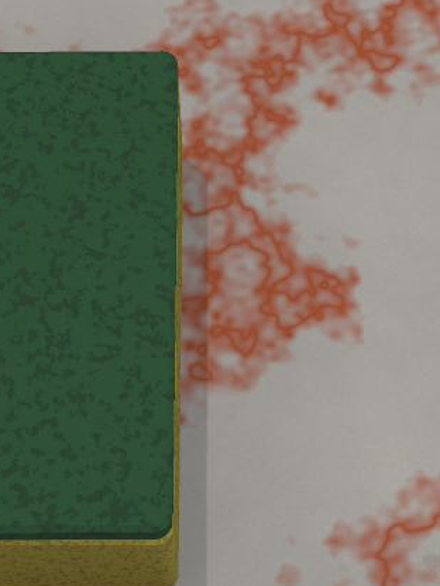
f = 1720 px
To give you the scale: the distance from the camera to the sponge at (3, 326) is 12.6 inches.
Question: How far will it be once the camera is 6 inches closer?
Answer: 6.6 inches.

